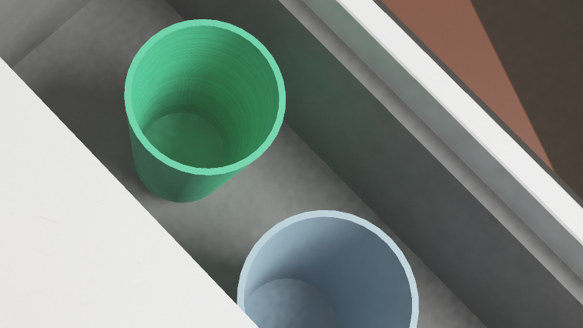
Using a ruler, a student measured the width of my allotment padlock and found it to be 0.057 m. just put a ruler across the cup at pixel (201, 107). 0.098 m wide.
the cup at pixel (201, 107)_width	0.098 m
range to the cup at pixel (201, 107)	0.838 m
